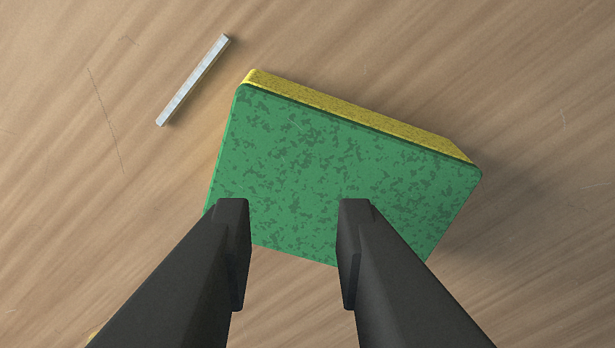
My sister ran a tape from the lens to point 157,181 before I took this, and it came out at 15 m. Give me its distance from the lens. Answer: About 15.4 cm, going by the photo. Is 15 m a typo?
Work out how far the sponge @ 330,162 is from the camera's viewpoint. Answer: approx. 11.5 cm
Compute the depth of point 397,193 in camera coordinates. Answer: approx. 12.1 cm
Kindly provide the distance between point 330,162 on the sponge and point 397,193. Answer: approx. 2.7 cm
